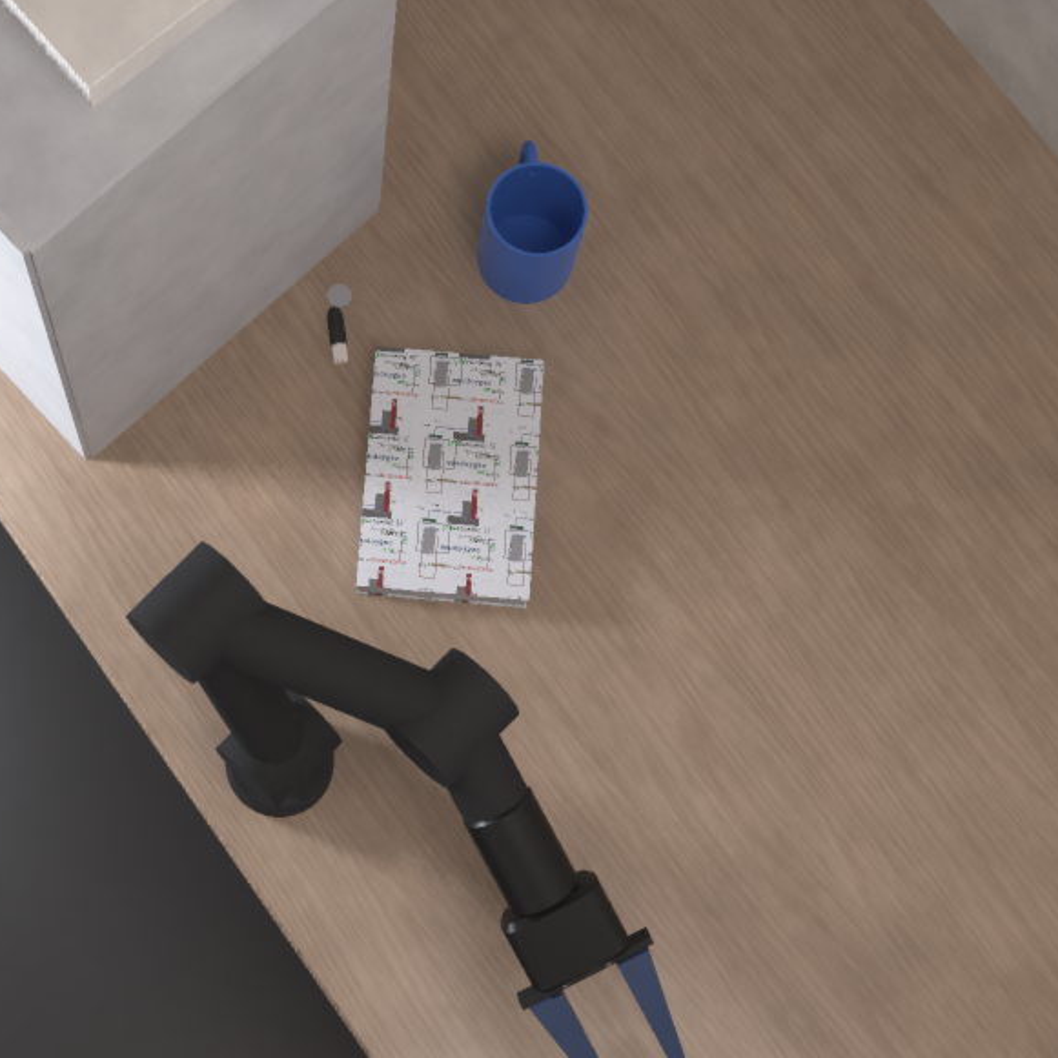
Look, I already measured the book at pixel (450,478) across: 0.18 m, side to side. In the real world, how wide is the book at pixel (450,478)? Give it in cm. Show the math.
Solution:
Physical size ≈ 18.0 cm (your figure)
No estimate is needed, so the answer is 18.0 cm.
